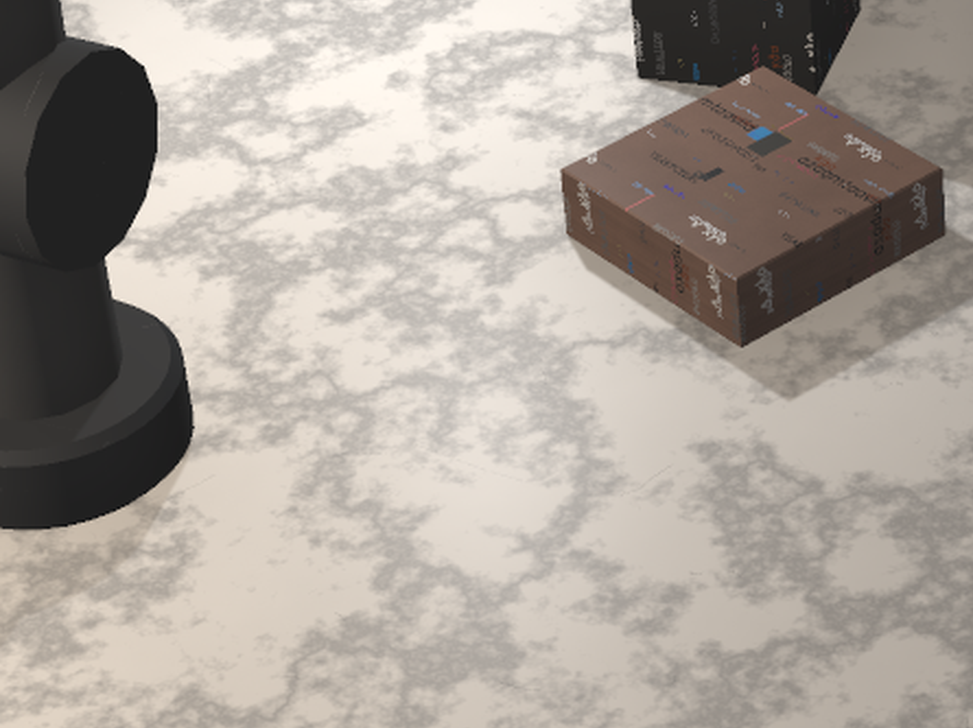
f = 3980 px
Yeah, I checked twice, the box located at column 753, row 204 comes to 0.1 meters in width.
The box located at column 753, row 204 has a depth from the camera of 1.34 meters.
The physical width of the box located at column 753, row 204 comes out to 0.1 meters.
